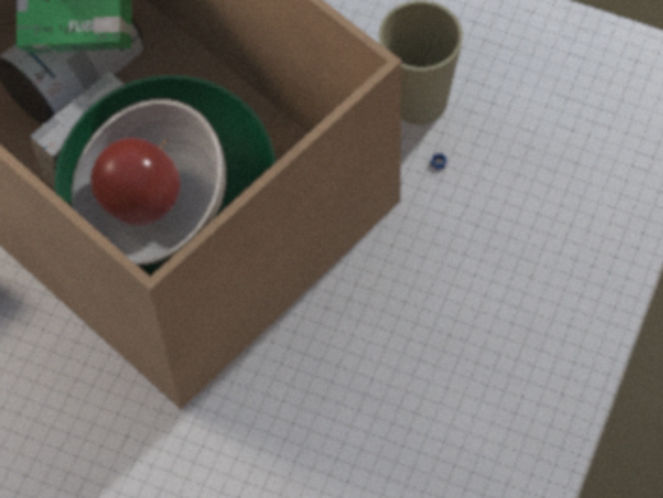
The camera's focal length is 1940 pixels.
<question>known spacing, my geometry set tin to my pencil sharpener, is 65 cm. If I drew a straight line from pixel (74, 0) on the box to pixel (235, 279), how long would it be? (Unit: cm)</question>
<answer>29 cm.</answer>
